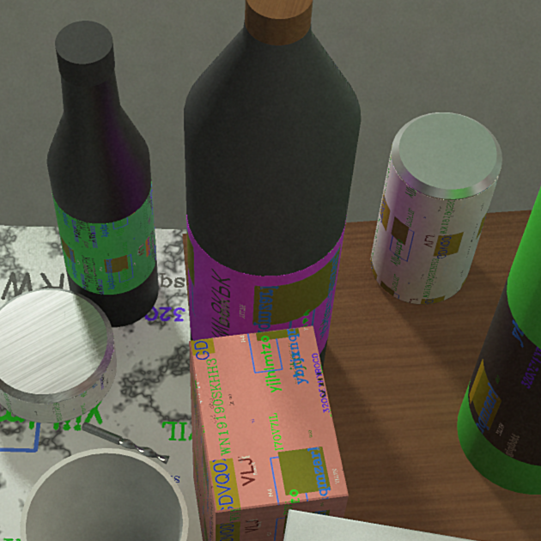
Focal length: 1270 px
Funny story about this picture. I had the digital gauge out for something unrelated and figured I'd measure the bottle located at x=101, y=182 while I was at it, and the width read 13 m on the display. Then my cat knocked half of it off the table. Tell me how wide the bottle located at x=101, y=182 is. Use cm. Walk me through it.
13 m can't be right, so I'll go by the picture.
Distance from the camera: about 73.2 cm
Opposite edges: (50, 182), (150, 165)
Size in pixels = sqrt((150 - 50)^2 + (182 - 165)^2) = 101 px
Real size = distance from the camera * size in pixels / focal length = 73.2 * 101 / 1270 = 5.8 cm
